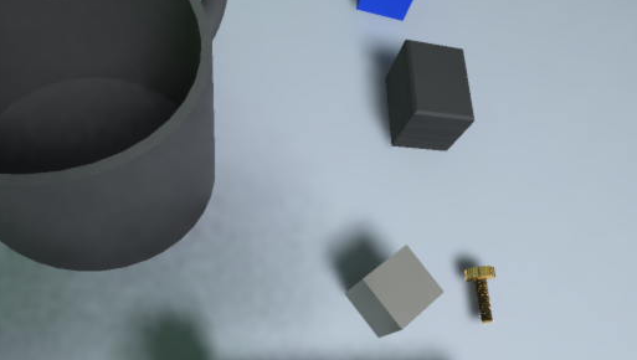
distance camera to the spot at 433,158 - 9.5 inches
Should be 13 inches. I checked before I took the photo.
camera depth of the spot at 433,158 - 13 inches
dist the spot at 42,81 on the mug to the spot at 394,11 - 9.5 inches
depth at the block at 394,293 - 9.4 inches
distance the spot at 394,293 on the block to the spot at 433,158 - 5 inches
